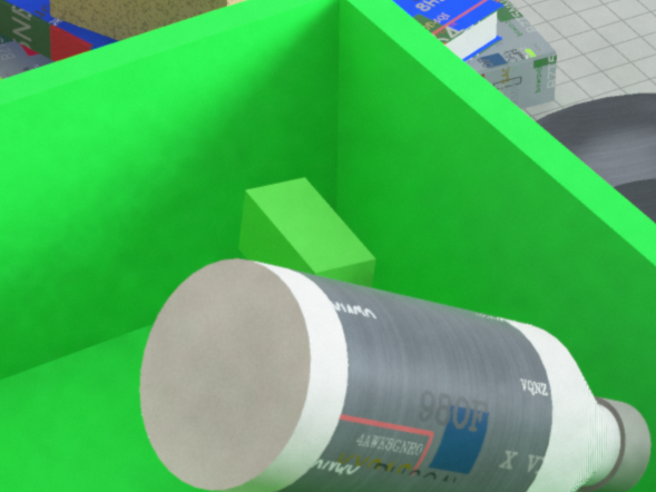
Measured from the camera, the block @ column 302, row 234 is 1195 mm away.
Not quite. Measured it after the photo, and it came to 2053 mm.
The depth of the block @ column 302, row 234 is 2053 mm.
